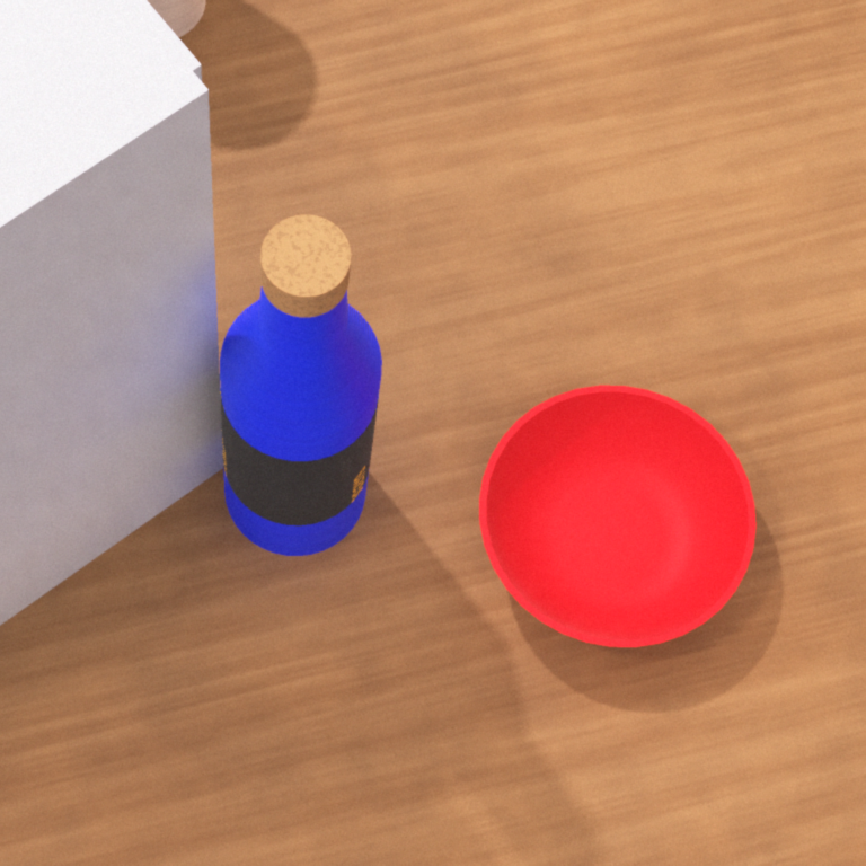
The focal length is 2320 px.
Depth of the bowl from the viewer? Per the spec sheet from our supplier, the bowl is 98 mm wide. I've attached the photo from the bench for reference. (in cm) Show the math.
Actual size ≈ 9.8 cm (given)
Opposite edges: (479, 516), (754, 516)
Size in pixels = 754 − 479 = 275 px
Depth = focal length × actual size / size in pixels = 2320 × 9.8 / 275 = 82.7 cm
